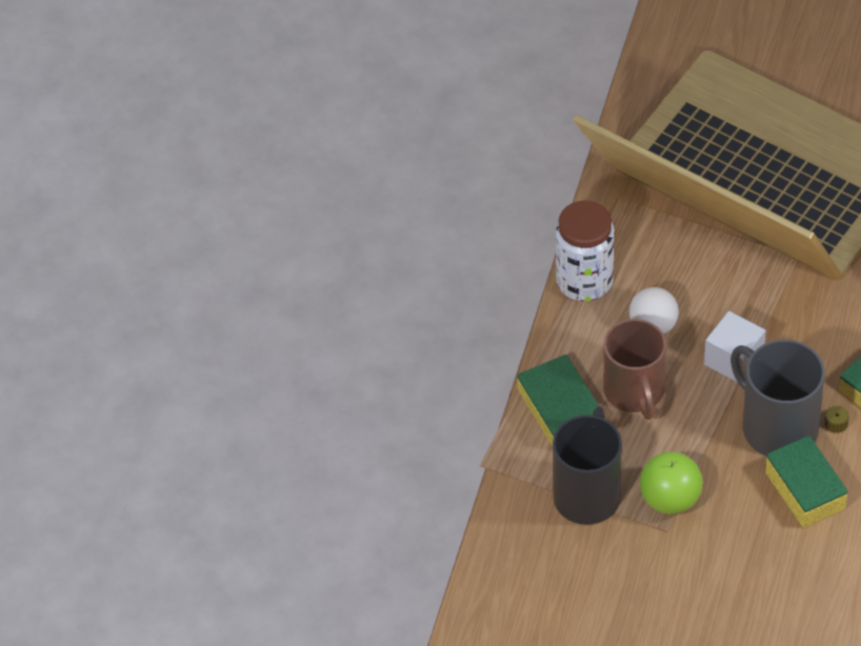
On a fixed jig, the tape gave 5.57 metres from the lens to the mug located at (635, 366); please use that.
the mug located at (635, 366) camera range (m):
5.57
